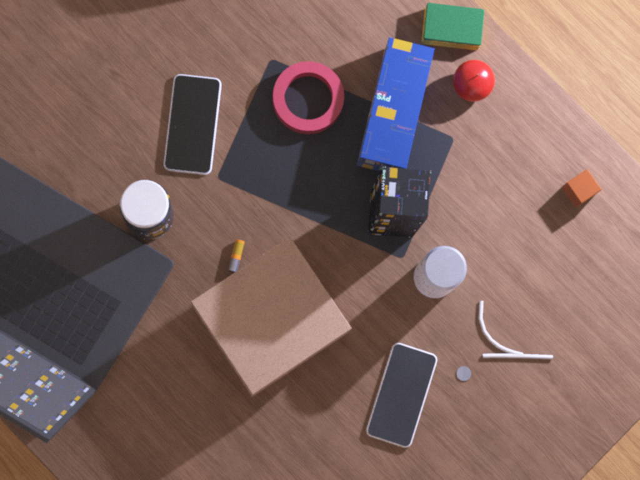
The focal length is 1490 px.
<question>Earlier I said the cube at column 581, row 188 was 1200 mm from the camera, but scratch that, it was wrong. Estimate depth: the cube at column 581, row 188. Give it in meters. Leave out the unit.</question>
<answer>2.32</answer>
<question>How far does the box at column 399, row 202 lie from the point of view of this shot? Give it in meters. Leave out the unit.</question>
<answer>2.14</answer>
